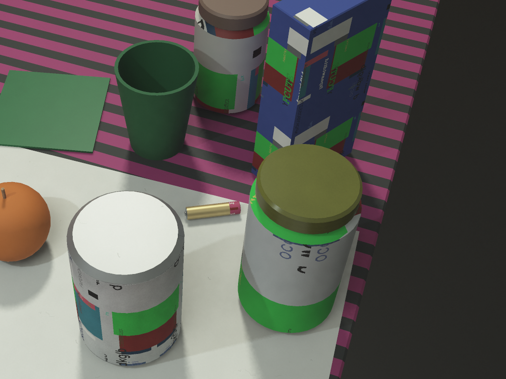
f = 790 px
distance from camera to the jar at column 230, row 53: 25.9 inches
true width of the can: 2.8 inches
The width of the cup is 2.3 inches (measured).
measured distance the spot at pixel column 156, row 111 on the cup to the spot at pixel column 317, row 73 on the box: 5.1 inches
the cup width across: 2.3 inches
